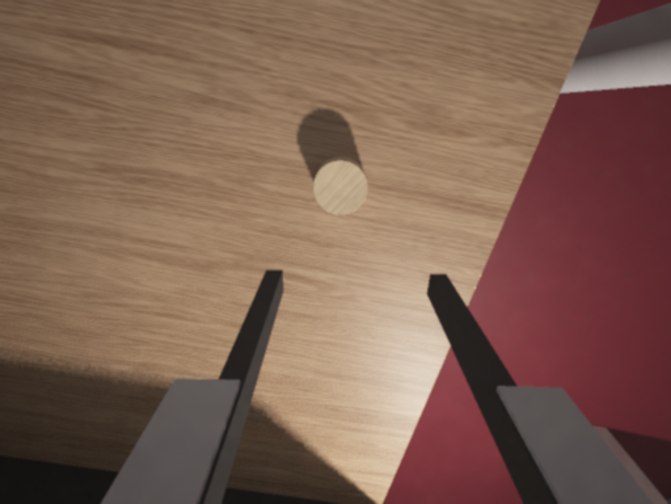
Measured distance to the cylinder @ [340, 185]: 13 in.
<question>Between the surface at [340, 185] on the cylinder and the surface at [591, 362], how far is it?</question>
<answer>~59 in.</answer>
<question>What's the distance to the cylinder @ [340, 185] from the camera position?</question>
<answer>13 in.</answer>
